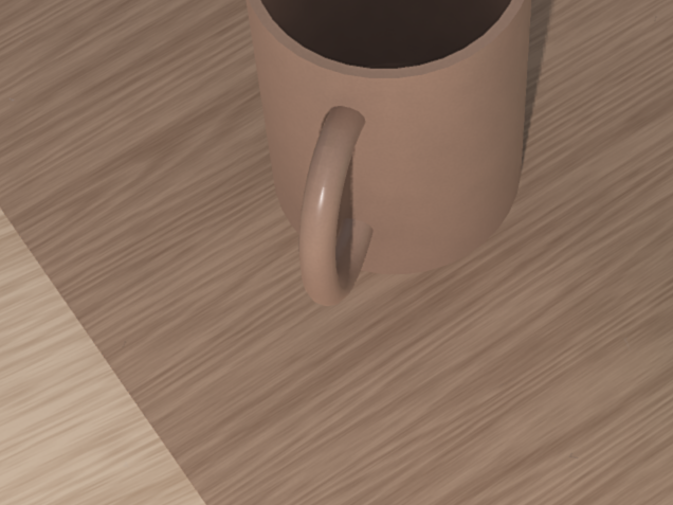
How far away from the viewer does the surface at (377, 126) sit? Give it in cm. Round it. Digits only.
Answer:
53
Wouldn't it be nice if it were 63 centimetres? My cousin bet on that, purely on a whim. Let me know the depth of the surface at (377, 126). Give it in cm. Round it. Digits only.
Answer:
53
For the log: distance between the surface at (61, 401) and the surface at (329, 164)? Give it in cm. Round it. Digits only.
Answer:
13
